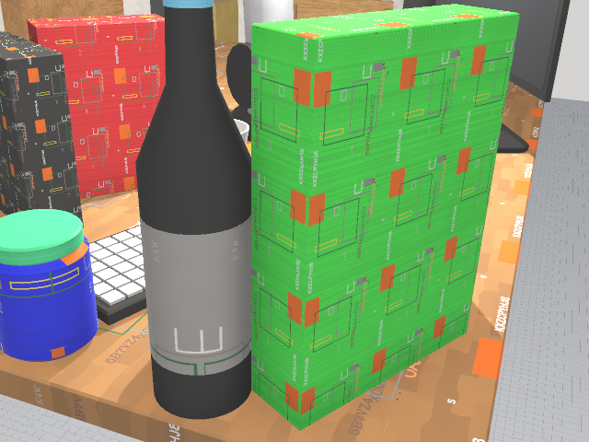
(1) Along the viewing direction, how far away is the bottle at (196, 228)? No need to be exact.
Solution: 41 centimetres
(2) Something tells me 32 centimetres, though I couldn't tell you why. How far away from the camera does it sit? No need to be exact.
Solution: 41 centimetres
